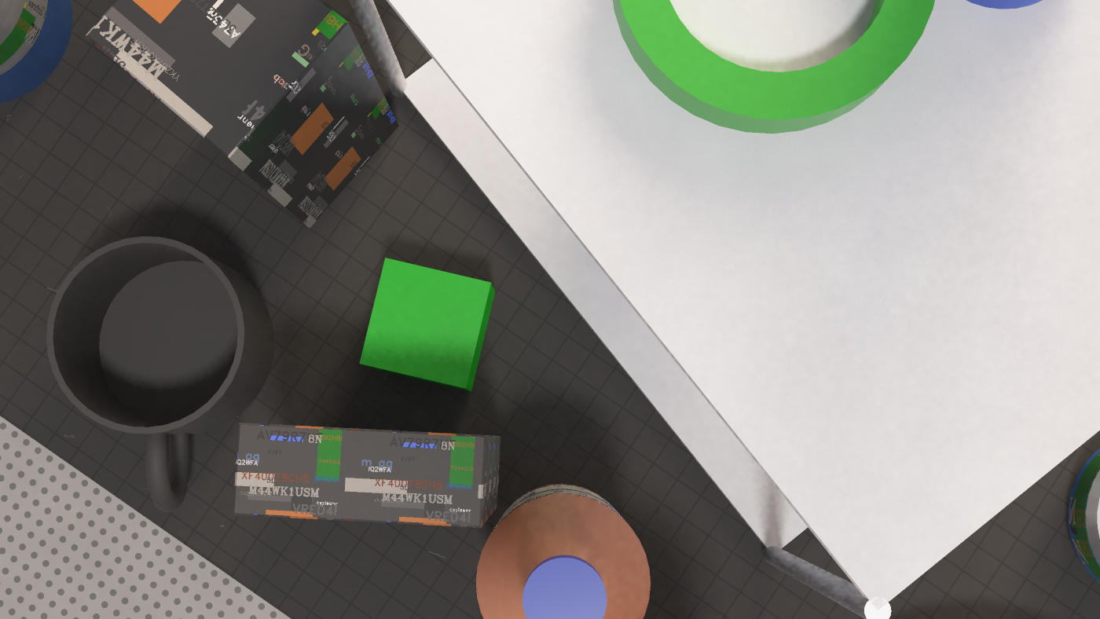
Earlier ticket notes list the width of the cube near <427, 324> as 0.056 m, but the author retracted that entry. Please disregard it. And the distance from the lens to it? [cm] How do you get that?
Real size: about 5.3 cm
Opposite edges: (372, 311), (483, 337)
Apparent size = sqrt((483 - 372)^2 + (337 - 311)^2) = 114 px
Focal length: about 1580 px
Depth = focal length * real size / apparent size = 1580 * 5.3 / 114 = 73.5 cm
